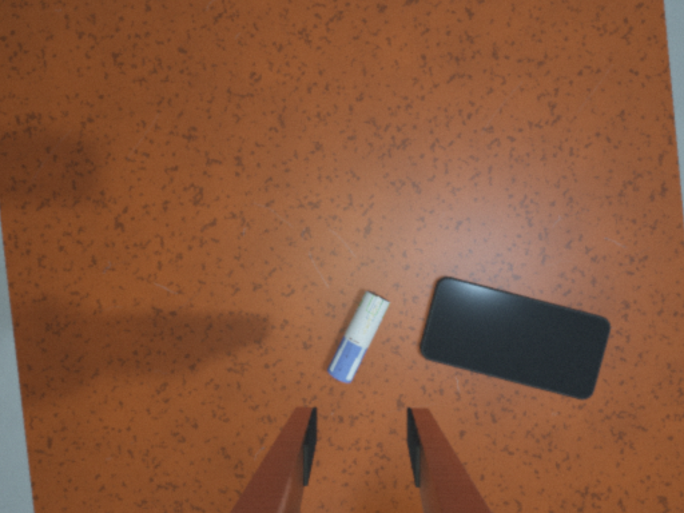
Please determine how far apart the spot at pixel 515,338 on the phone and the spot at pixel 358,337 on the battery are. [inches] ~4.9 inches.
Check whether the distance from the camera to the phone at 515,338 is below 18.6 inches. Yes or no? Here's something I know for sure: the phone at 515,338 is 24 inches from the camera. No.
